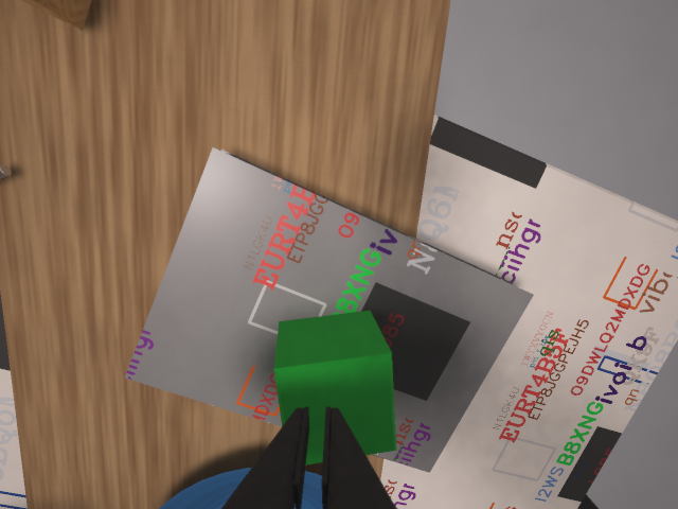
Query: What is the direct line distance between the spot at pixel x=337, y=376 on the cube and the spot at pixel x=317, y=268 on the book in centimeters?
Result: 6 cm
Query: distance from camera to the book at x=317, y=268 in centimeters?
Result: 18 cm
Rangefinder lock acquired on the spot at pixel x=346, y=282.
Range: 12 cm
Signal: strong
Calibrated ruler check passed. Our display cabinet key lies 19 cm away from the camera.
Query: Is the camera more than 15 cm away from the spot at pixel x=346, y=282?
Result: no
